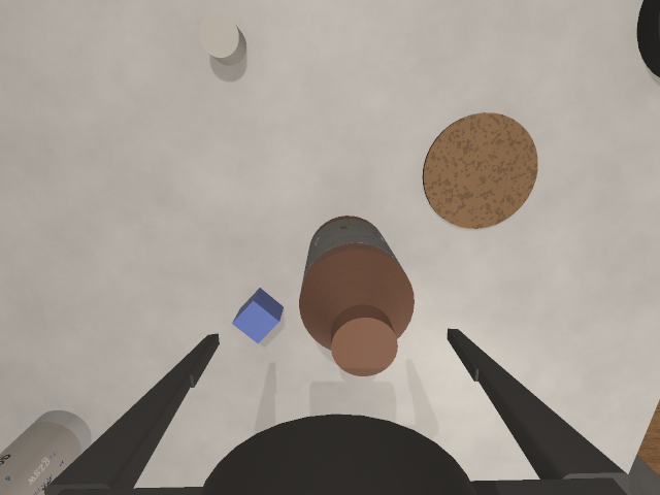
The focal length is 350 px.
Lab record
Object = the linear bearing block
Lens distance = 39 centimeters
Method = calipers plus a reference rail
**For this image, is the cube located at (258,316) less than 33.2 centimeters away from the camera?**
yes

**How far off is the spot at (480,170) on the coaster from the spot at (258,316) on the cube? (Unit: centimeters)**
21.1 centimeters

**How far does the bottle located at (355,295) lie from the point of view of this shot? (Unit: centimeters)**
17.1 centimeters

